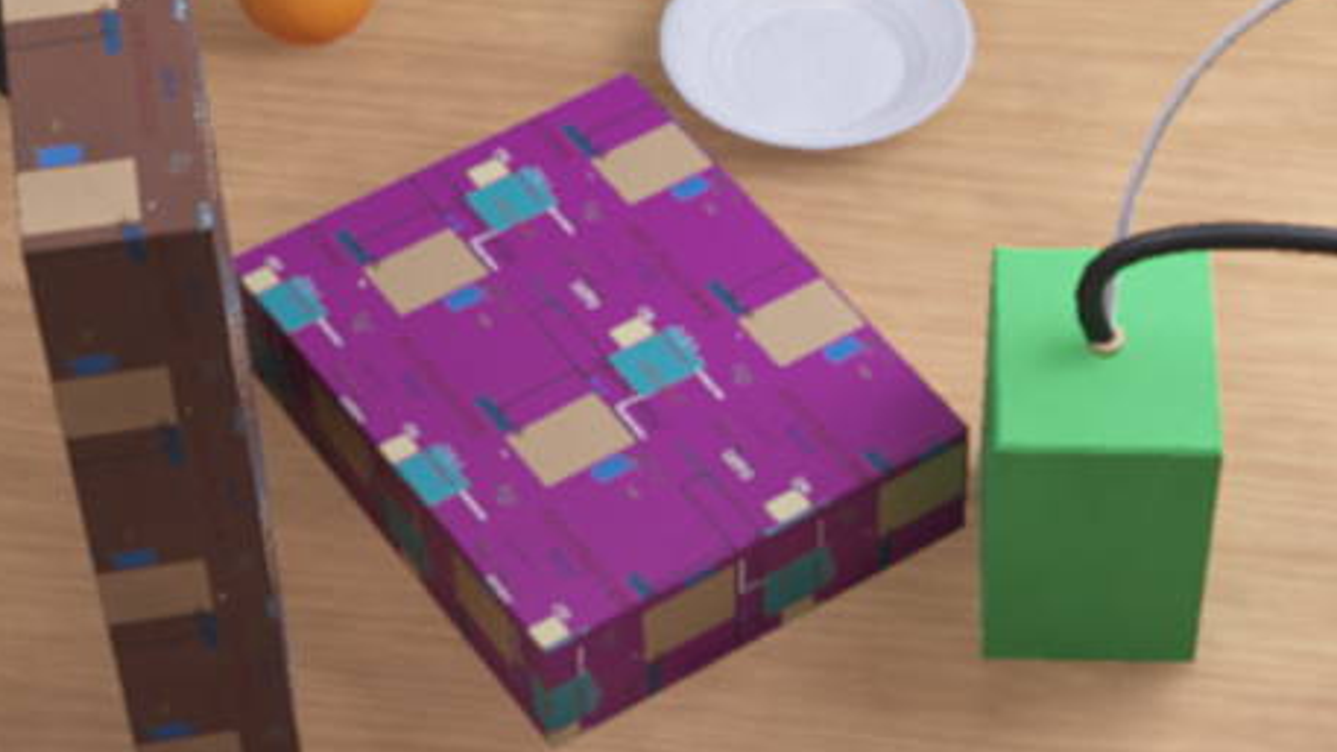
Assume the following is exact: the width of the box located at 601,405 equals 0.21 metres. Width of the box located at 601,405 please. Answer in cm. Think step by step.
Real size ≈ 21.0 cm (your figure)
So the width is 21.0 cm.
